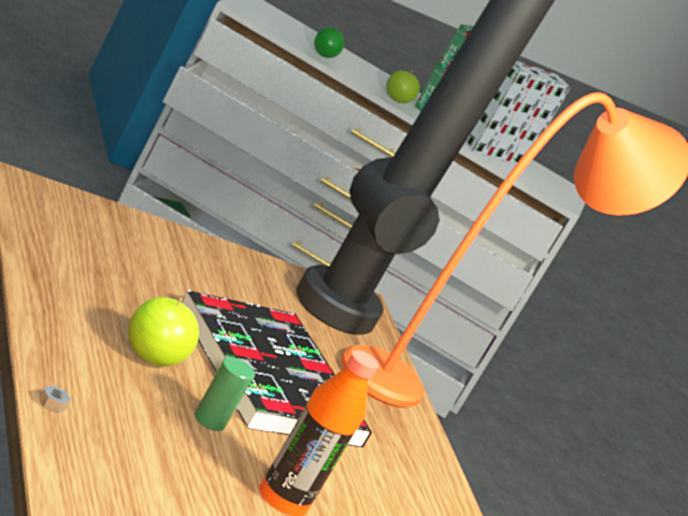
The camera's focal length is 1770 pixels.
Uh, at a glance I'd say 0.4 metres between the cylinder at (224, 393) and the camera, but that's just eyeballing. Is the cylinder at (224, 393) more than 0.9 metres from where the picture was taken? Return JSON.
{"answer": true}
